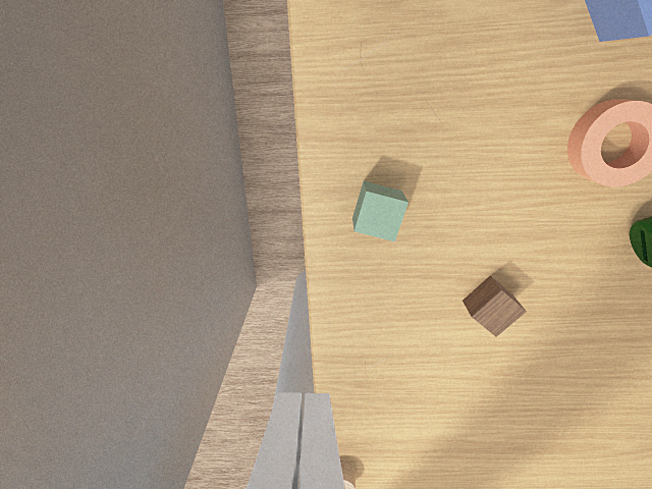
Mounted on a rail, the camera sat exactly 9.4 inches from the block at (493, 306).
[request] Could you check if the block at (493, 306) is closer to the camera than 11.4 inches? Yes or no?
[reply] Yes.
